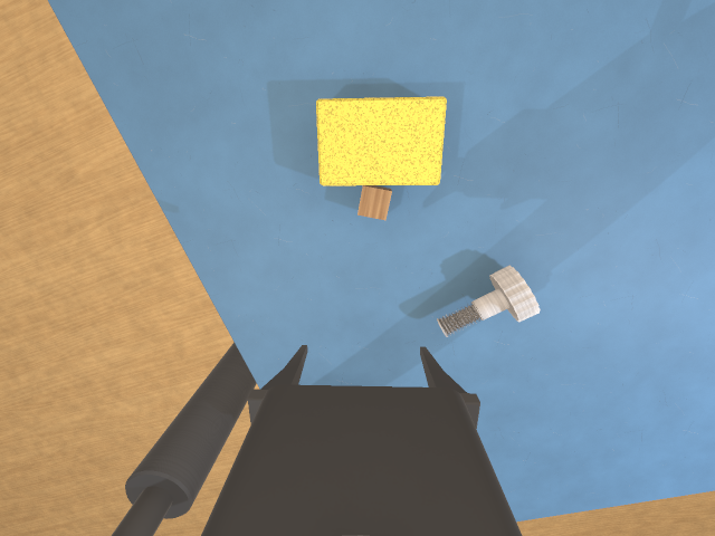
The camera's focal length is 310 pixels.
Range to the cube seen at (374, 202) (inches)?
I'd say 10.1 inches.

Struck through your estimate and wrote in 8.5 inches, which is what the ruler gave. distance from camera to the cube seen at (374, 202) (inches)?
According to the information above, 8.5 inches.

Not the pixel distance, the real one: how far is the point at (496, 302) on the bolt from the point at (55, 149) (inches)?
It comes to 49.9 inches.

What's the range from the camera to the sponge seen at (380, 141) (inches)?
That's 7.6 inches.

